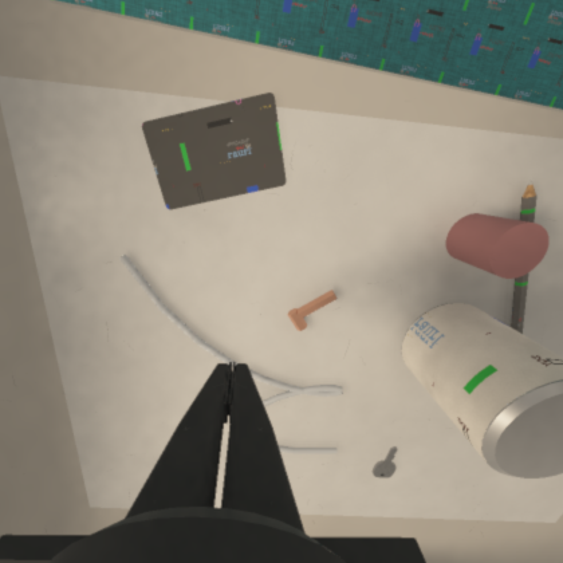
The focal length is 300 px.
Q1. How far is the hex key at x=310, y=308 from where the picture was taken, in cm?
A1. Approx. 24.5 centimetres

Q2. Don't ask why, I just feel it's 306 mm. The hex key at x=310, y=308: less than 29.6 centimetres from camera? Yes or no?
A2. Yes

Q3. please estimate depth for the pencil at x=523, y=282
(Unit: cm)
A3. Approx. 25.8 centimetres

